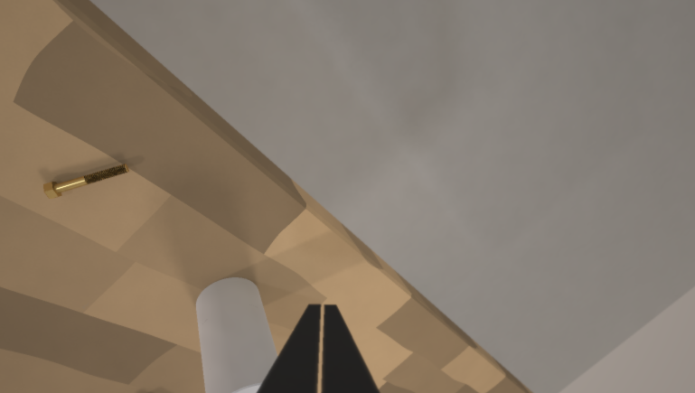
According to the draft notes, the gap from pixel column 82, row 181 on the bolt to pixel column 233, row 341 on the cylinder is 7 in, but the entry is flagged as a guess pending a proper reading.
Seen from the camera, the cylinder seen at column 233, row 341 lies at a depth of 7.2 in.
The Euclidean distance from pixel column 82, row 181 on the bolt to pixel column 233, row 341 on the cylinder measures 3.8 in.
